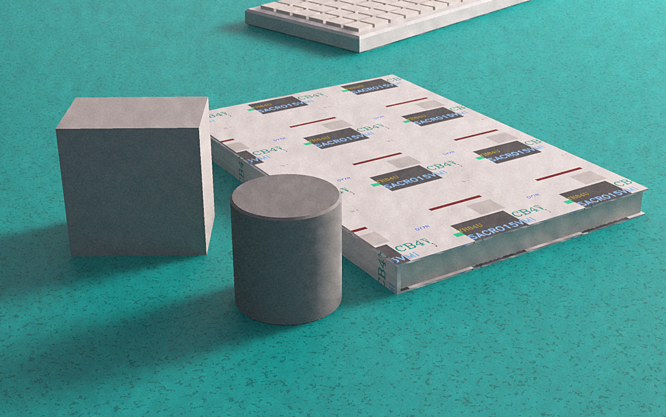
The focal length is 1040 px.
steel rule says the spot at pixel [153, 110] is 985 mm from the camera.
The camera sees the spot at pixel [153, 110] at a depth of 985 mm.
